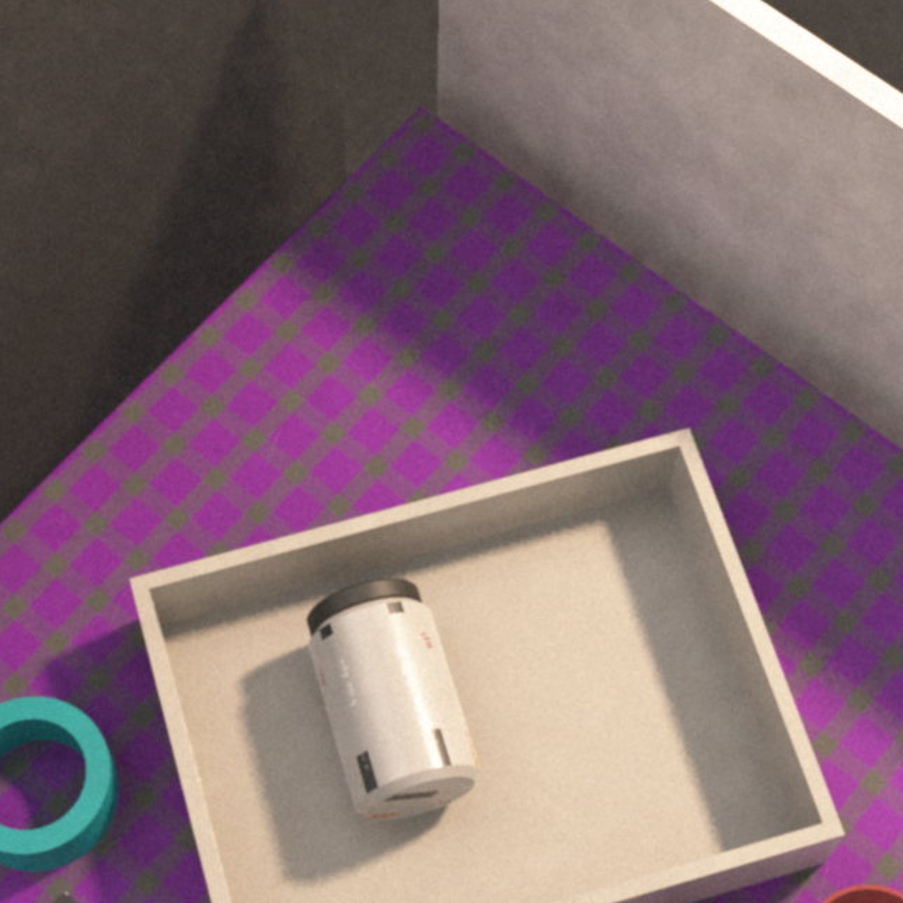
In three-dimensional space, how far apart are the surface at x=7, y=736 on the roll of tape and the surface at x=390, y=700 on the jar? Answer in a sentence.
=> The vector from the surface at x=7, y=736 on the roll of tape to the surface at x=390, y=700 on the jar has a length of 0.9 ft.
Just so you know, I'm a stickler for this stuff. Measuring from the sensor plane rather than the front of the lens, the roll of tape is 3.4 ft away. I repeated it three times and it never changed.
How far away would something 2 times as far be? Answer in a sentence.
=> That comes to 6.8 ft.
